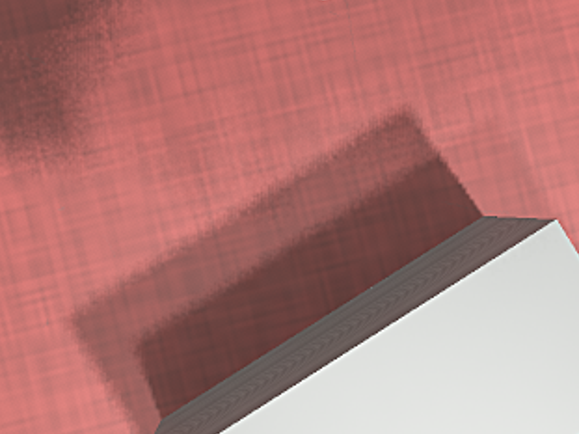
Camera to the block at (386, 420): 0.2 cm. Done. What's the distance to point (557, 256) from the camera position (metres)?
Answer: around 0.197 m
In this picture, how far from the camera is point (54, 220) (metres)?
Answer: around 0.261 m
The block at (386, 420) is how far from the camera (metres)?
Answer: About 0.197 m, going by the photo. Is 0.2 cm a typo?
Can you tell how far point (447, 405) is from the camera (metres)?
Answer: around 0.197 m
